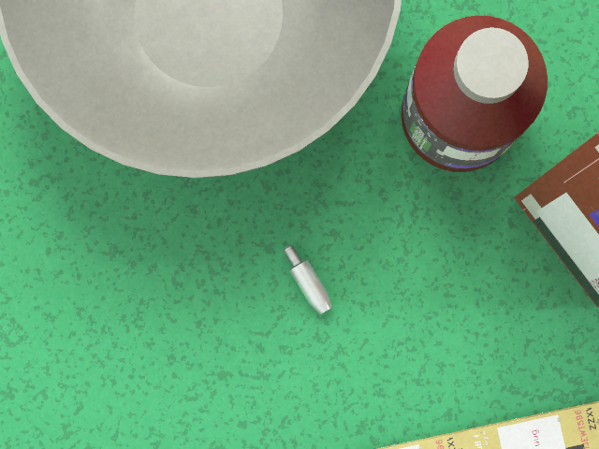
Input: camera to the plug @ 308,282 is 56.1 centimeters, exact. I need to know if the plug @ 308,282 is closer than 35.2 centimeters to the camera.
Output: No
